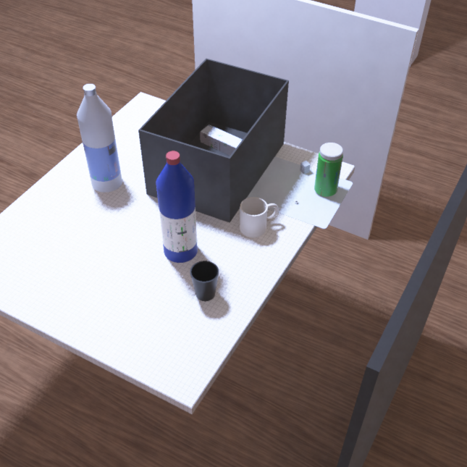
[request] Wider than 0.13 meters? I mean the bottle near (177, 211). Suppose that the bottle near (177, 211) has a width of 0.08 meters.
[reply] no
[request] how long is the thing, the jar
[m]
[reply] around 0.14 meters
